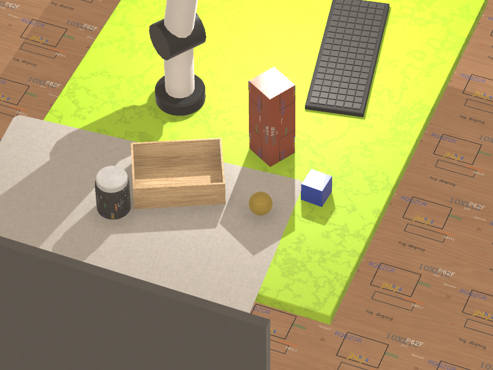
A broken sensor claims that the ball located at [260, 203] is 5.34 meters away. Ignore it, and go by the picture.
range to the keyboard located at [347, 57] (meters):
5.1
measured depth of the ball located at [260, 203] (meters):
4.76
